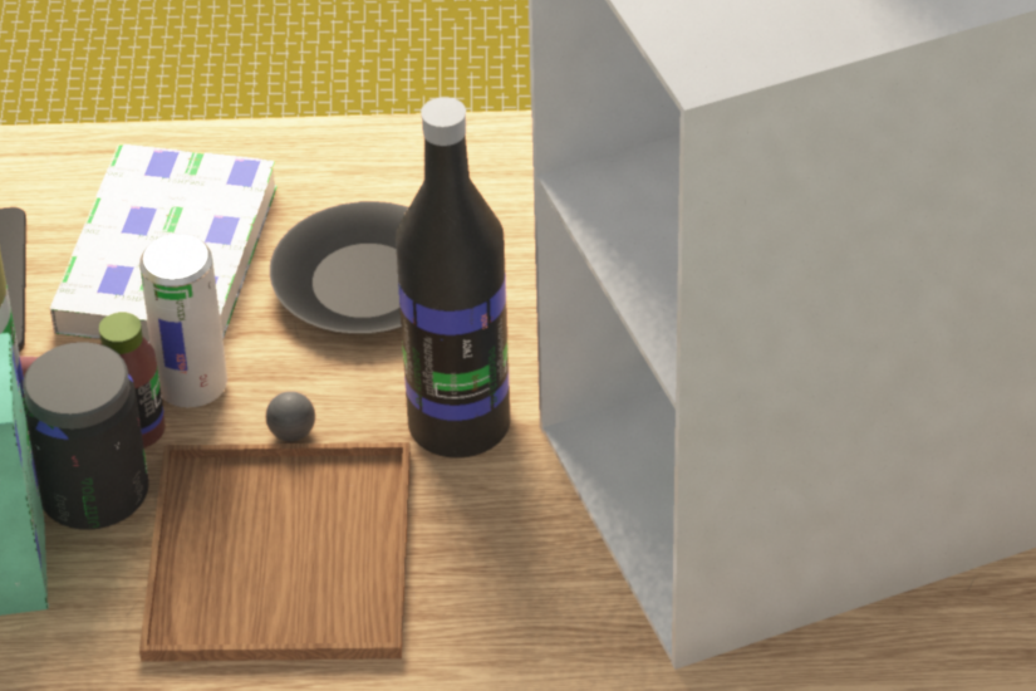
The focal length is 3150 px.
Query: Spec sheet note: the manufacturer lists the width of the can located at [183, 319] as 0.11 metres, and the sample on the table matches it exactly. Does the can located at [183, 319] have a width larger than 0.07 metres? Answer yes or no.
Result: Yes
